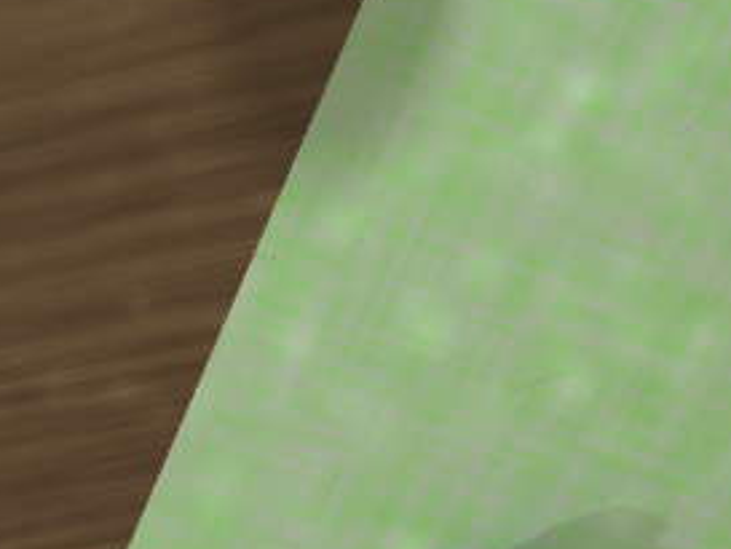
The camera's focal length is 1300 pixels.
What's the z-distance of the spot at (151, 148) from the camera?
Somewhere near 0.23 metres.
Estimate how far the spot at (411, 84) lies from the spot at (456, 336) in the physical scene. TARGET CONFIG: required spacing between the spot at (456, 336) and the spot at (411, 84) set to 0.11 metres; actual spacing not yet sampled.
Around 0.051 metres.
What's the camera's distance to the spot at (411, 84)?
Approximately 0.231 metres.
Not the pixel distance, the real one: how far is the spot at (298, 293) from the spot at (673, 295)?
It's about 0.072 metres.
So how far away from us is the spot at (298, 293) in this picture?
I'd estimate 0.245 metres.
